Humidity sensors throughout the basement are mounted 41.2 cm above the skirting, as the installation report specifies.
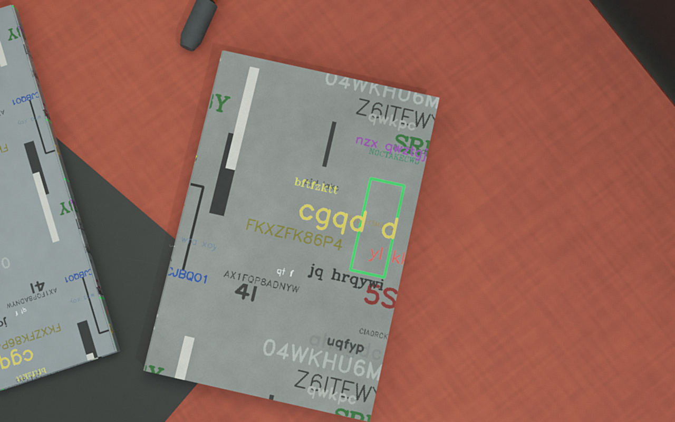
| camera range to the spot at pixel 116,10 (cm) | 71.4 |
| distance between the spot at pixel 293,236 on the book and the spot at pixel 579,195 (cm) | 19.2 |
